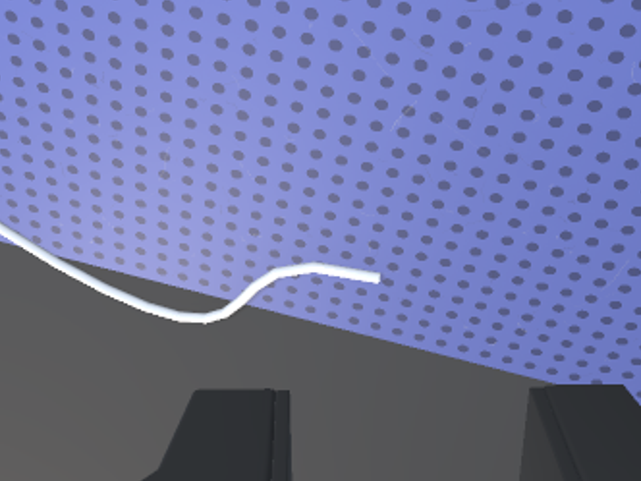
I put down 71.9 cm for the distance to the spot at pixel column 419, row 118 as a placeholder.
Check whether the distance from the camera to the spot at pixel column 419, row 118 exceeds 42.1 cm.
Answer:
nope
